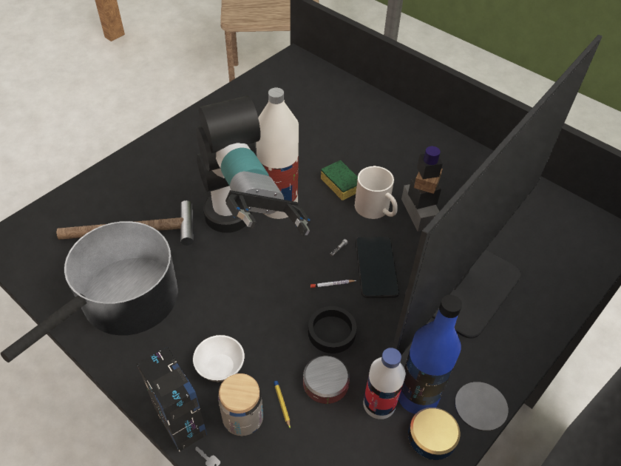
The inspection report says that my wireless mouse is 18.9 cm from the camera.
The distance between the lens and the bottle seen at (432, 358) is 96.4 cm.
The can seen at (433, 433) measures 8.2 cm across.
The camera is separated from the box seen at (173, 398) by 94.6 cm.
